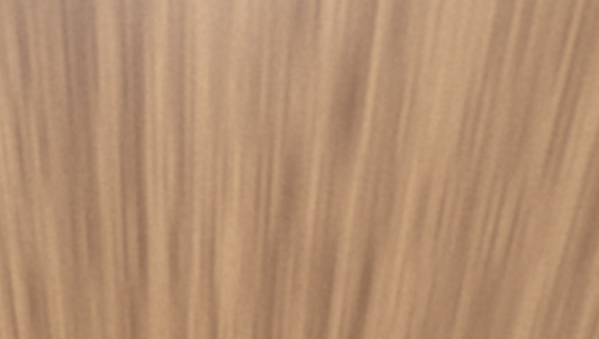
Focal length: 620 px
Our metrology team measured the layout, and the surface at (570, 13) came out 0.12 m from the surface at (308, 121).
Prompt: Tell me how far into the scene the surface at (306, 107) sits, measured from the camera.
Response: 0.283 m

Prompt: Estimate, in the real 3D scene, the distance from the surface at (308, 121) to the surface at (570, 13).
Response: 0.12 m

